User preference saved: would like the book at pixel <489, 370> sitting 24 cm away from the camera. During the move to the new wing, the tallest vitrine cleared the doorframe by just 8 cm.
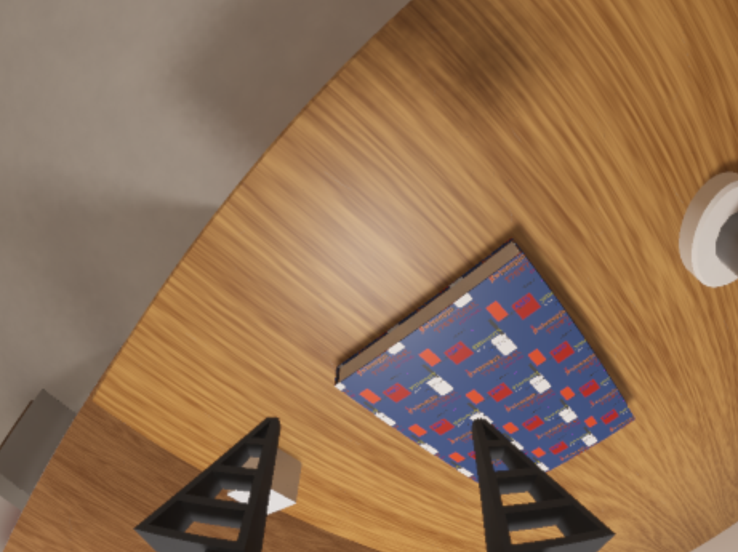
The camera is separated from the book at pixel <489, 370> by 28 cm.
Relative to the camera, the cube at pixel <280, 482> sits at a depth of 34 cm.
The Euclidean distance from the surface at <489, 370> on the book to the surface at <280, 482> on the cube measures 21 cm.
